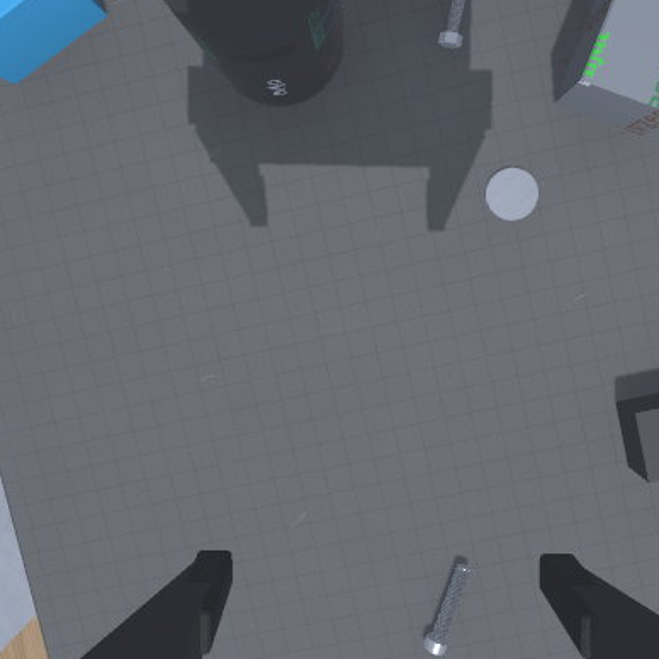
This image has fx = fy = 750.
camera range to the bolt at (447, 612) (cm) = 31.7
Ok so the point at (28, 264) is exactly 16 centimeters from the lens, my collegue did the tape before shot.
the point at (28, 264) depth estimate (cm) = 16
